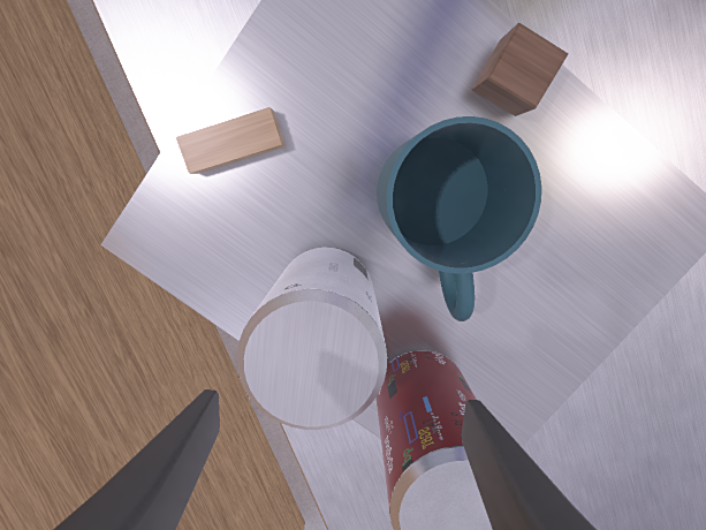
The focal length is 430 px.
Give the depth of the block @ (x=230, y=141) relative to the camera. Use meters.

That's 0.268 metres.

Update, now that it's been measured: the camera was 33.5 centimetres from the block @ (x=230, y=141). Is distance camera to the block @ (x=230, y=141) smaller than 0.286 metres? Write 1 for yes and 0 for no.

0

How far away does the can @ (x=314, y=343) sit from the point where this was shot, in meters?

The camera is 0.228 metres from the can @ (x=314, y=343).

